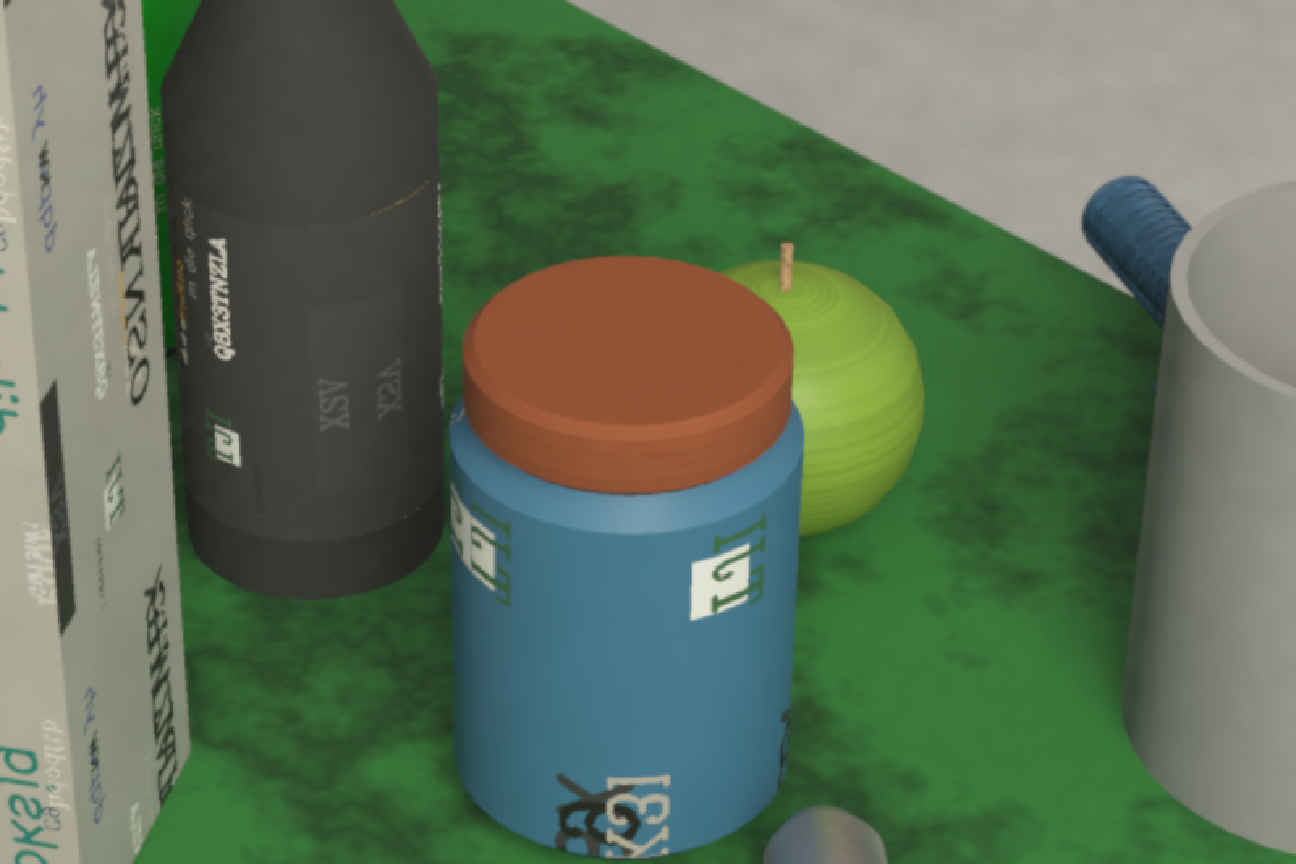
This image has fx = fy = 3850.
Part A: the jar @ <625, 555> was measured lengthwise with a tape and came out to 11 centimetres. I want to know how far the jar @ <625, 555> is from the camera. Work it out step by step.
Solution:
True size ≈ 11.0 cm (given)
Opposite edges: (626, 256), (626, 859)
Size in pixels = 859 - 256 = 603 px
Depth = focal length · true size / size in pixels = 3850 · 11.0 / 603 = 70.2 cm
